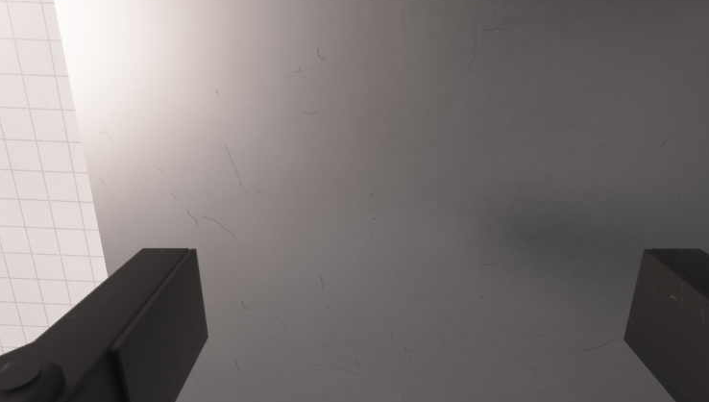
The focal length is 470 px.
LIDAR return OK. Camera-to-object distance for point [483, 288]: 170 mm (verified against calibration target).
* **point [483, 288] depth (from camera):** 170 mm
